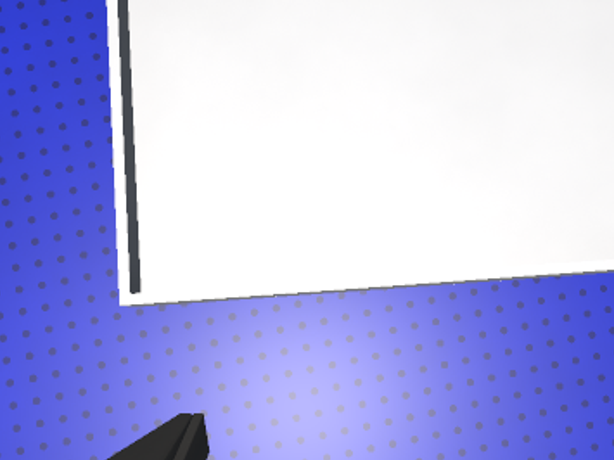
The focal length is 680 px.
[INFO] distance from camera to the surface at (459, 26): 0.35 meters.
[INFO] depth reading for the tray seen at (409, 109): 0.35 meters.
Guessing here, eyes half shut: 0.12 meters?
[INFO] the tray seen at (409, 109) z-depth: 0.35 meters.
